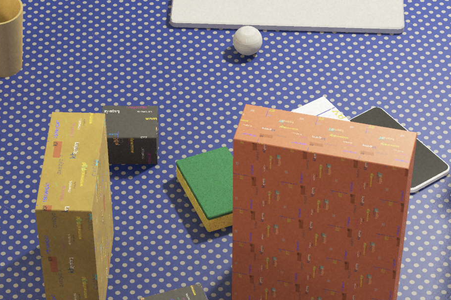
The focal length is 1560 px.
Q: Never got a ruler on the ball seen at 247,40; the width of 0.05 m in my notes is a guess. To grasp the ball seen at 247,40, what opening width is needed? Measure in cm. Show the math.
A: Depth ≈ 217.7 cm
Edge pixels: (233, 40), (262, 40)
Apparent size = 262 - 233 = 29 px
Physical size = depth * apparent size / focal length = 217.7 * 29 / 1560 = 4.0 cm
